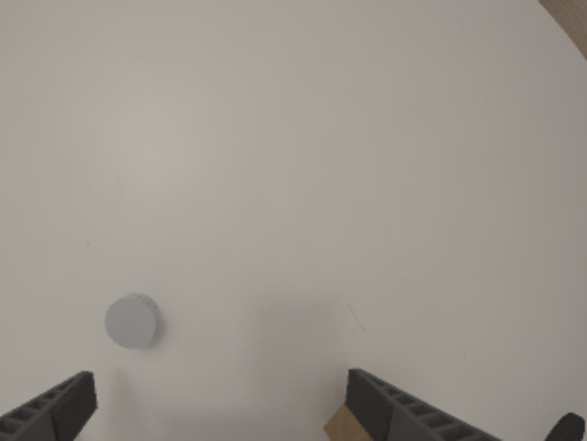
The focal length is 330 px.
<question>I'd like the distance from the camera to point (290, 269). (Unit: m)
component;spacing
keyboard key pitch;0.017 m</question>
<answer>0.162 m</answer>
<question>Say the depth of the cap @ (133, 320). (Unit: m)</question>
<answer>0.127 m</answer>
